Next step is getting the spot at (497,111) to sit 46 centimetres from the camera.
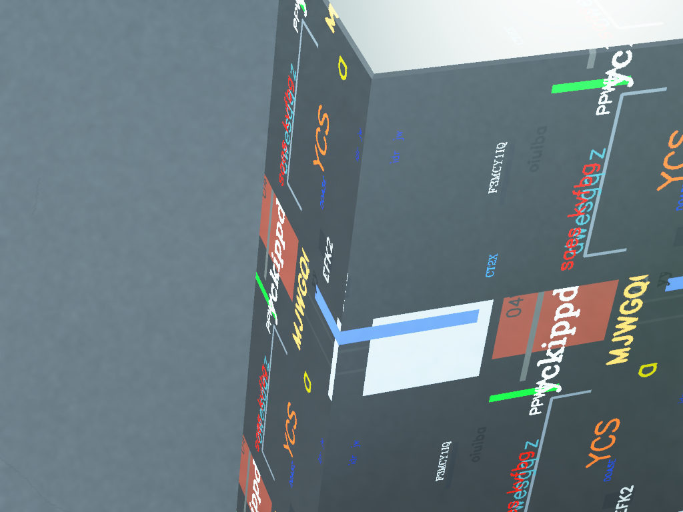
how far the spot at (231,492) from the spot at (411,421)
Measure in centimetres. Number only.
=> 15.6
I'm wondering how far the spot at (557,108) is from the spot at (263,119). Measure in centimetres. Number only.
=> 37.3
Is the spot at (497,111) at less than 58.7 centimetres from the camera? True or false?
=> true
